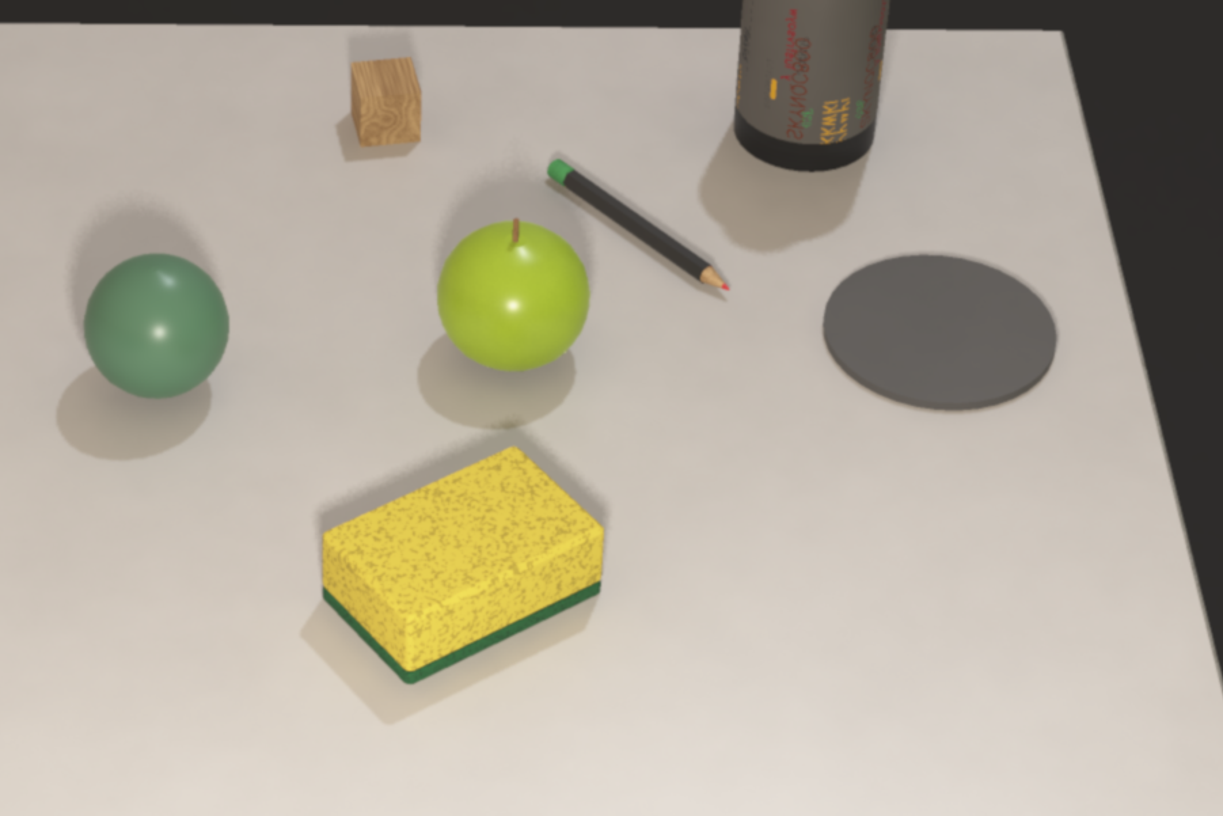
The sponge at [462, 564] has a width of 0.06 m.
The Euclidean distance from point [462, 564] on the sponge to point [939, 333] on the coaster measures 0.26 m.
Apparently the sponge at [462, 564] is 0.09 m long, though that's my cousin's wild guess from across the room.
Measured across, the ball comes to 0.06 m.
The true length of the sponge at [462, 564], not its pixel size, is 0.1 m.
